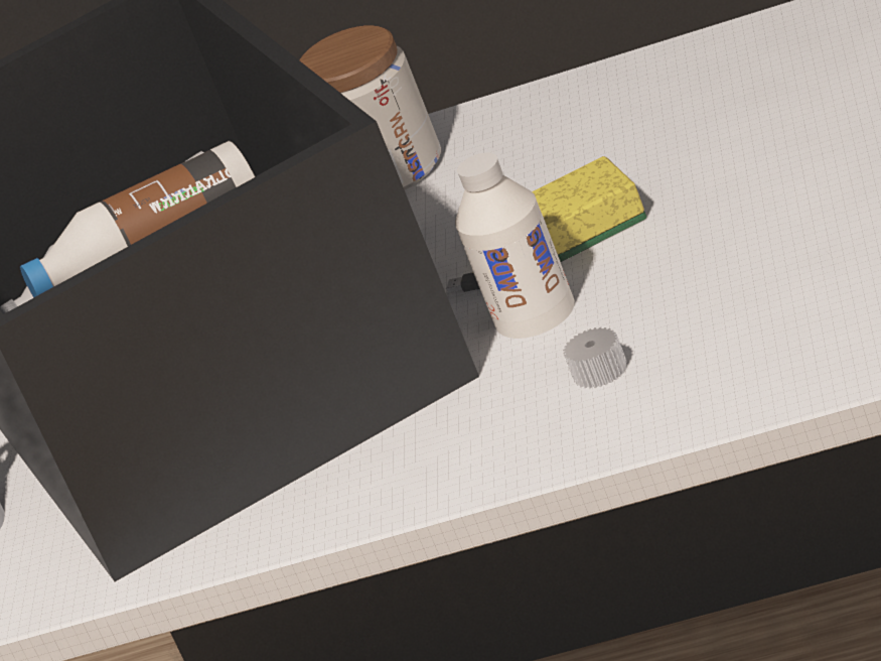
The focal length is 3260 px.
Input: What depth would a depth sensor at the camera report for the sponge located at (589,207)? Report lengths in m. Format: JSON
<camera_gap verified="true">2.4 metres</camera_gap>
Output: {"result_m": 2.4}
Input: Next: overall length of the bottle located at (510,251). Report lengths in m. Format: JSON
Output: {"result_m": 0.14}
